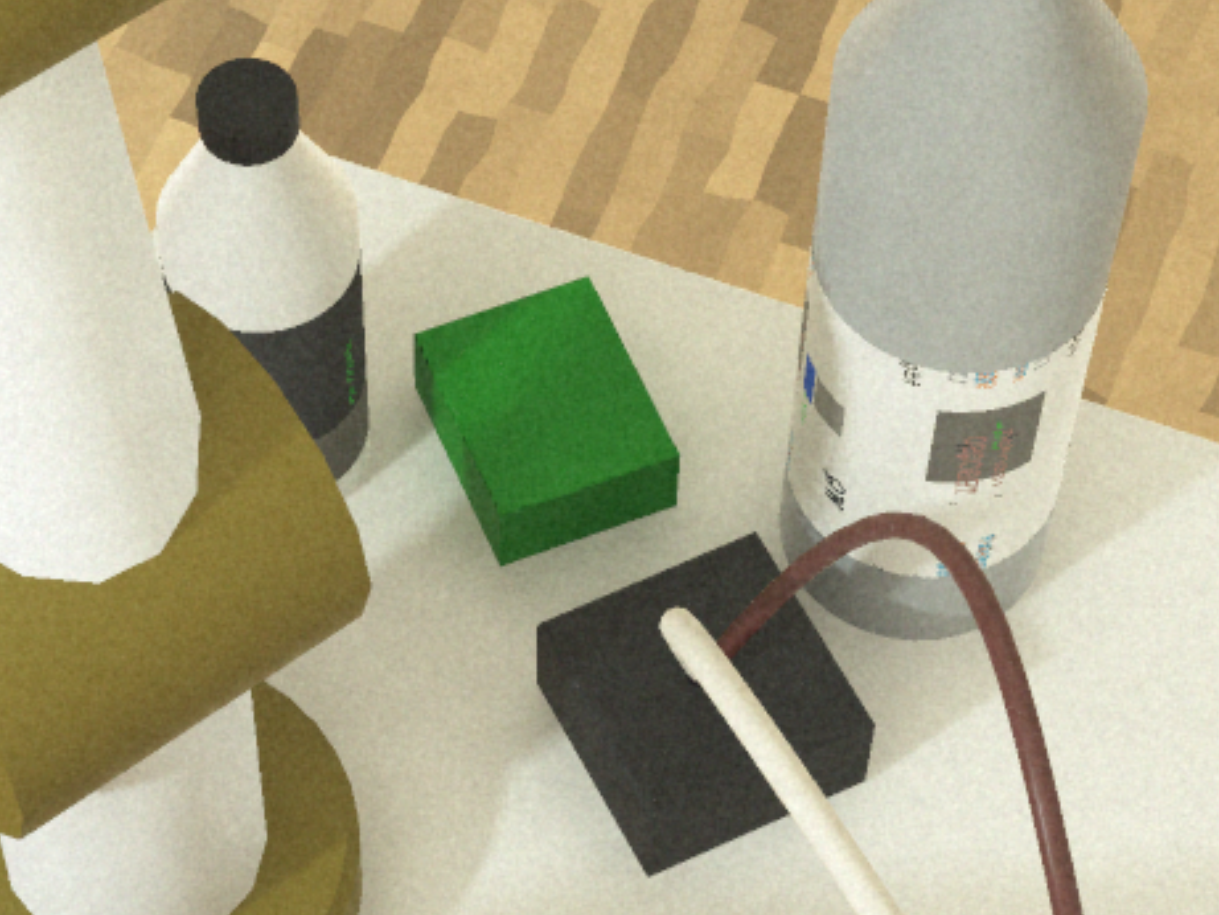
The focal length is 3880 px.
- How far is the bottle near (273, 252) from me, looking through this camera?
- 116.2 cm
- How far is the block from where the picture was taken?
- 126.4 cm
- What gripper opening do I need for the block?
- 6.7 cm
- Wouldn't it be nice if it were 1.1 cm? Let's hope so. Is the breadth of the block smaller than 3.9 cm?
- no
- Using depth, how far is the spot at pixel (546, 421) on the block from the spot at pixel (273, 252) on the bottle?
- 14 cm
